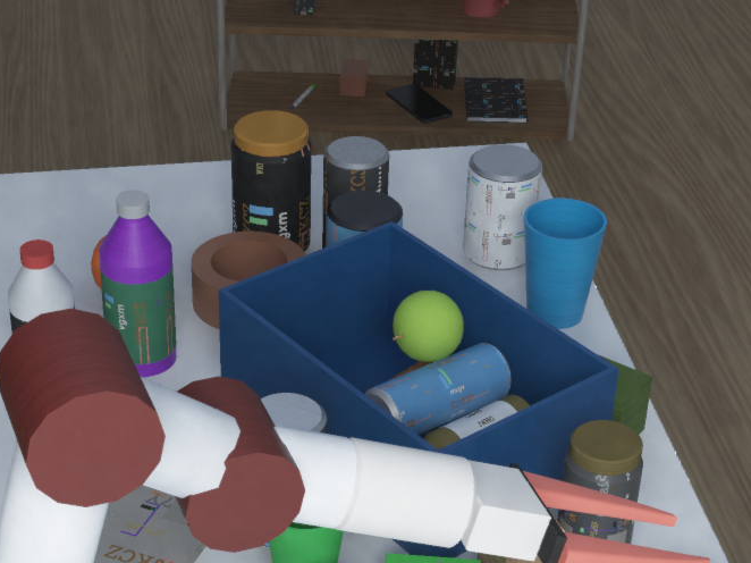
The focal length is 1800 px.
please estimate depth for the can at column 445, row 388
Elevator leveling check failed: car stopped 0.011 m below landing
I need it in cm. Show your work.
Real span ≈ 5.2 cm
Edges: (429, 363), (452, 419)
Span in the image = √((452 - 429)² + (419 - 363)²) = 61 px
Distance from the camera = focal length × real span / span in the image = 1800 × 5.2 / 61 = 153.4 cm
